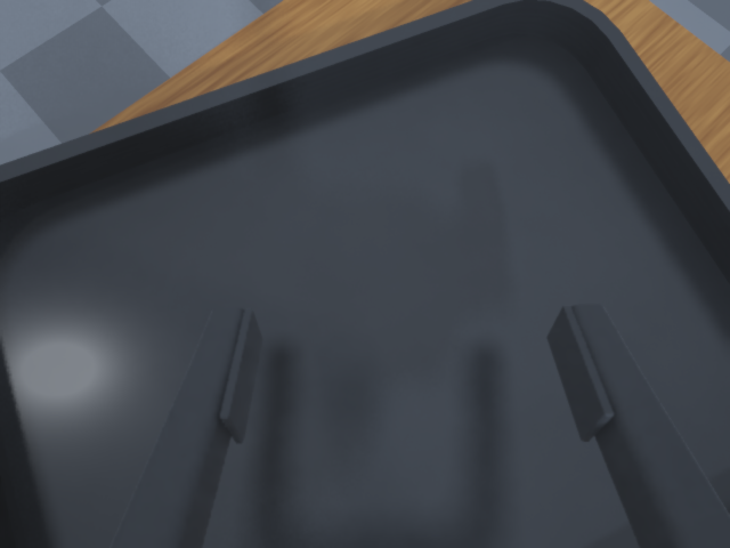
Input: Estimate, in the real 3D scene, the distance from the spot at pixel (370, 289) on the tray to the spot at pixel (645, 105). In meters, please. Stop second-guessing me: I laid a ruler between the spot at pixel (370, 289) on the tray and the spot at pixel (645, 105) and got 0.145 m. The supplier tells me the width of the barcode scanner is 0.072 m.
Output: 0.145
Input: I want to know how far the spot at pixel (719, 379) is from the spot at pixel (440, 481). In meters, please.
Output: 0.121
